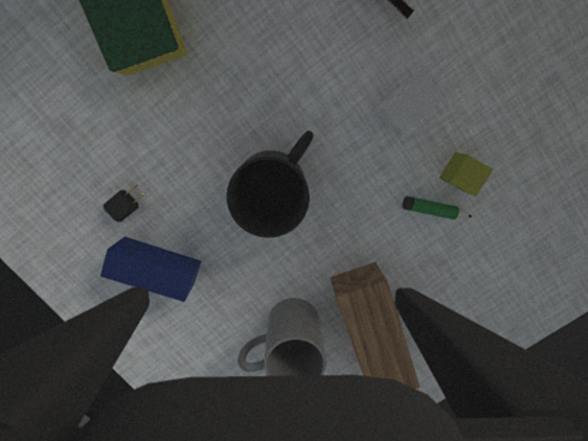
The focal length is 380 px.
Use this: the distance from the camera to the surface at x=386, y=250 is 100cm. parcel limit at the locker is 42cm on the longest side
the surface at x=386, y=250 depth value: 100cm
